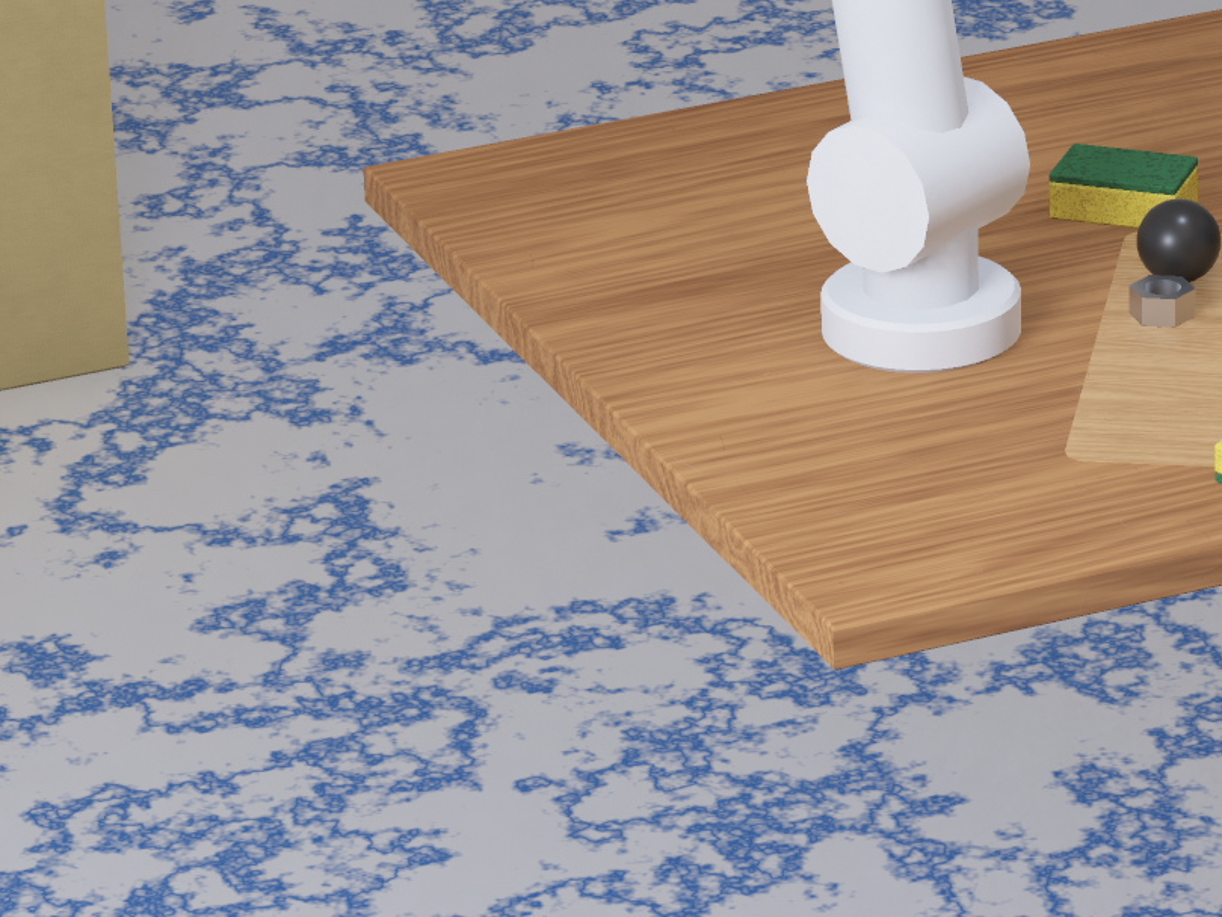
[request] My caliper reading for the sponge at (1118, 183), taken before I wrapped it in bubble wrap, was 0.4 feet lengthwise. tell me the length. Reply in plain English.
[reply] 0.4 feet end to end.
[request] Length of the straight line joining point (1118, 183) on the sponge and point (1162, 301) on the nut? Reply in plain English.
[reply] I get 0.7 feet.
